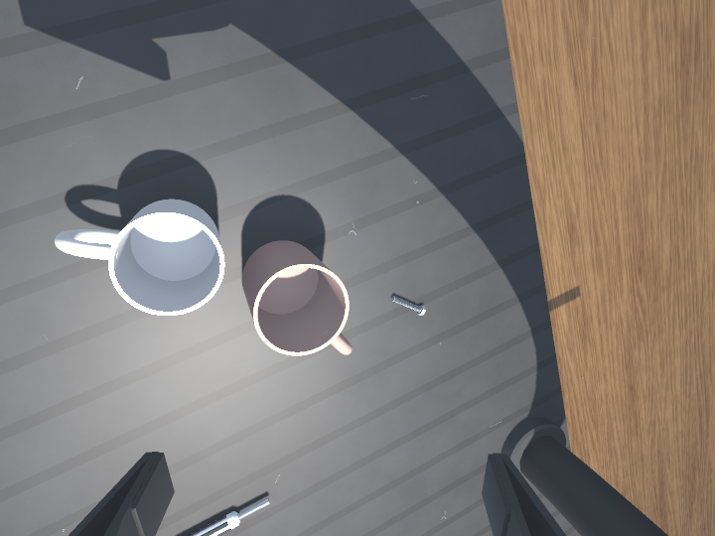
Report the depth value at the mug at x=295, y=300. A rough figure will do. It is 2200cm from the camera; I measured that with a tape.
It looks closer to 40cm, so I'd double-check that 2200cm.

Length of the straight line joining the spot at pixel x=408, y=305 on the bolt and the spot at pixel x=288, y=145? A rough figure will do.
roughly 19cm

